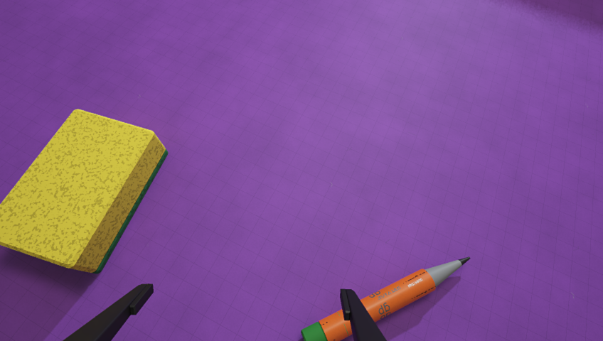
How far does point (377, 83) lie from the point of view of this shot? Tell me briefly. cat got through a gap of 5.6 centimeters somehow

Close to 31.3 centimeters.

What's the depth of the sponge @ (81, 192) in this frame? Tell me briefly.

21.2 centimeters.

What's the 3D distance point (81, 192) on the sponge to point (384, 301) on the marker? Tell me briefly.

22.5 centimeters

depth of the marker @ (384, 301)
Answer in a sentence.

It's roughly 20.8 centimeters from the lens.

